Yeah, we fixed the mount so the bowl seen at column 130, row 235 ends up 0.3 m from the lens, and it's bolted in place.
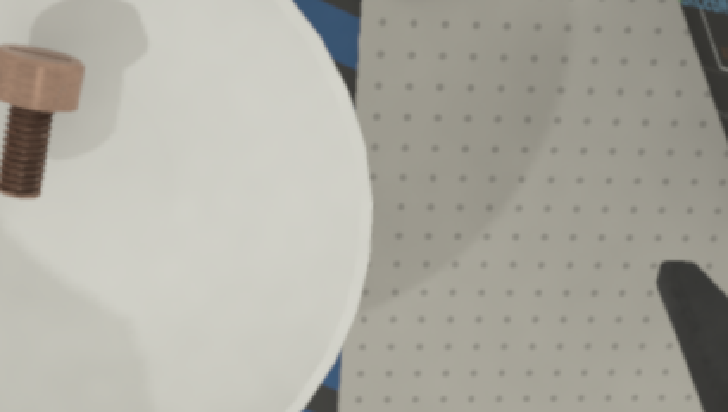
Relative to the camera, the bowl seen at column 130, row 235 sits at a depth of 0.3 m.
